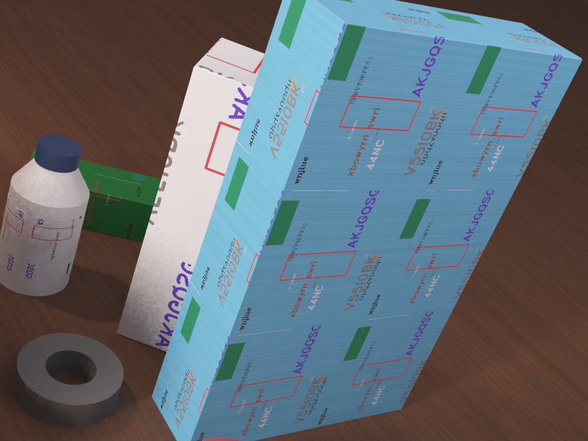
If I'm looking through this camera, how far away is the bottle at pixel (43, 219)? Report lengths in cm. It's 58 centimetres away.
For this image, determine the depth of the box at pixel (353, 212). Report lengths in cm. Maybe 48 centimetres.
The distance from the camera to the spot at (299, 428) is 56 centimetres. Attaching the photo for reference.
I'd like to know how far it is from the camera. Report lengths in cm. Depth: 56 centimetres.
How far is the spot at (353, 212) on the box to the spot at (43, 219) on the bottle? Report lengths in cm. It comes to 22 centimetres.
